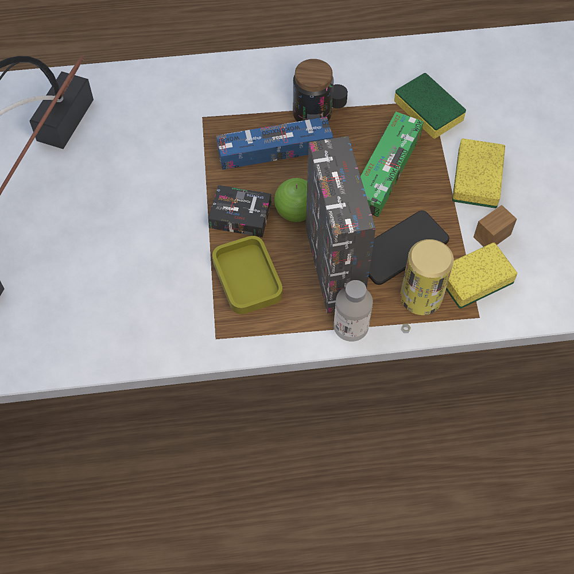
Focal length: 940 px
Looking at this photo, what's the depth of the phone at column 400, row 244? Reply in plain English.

It's 5 feet away.

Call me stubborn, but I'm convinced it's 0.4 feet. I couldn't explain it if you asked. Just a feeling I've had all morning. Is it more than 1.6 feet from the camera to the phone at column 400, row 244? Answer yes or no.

yes

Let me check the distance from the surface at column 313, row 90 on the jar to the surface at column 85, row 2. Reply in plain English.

~5.2 feet

